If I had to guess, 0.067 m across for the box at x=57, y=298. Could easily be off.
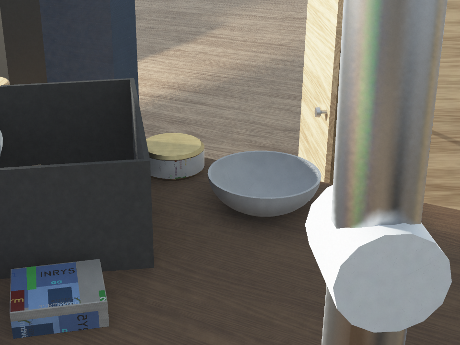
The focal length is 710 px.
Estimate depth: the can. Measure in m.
0.893 m.
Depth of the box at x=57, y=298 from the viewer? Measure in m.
0.633 m.
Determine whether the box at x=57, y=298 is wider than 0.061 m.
Yes.
